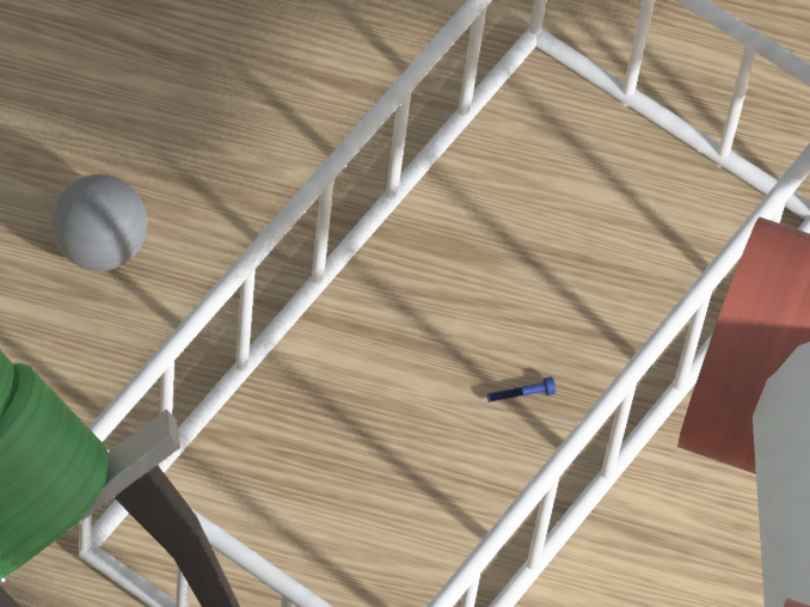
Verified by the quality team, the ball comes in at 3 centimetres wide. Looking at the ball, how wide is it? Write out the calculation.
Real size = 3.0 cm (given)
No estimate is needed, so the answer is 3.0 cm.
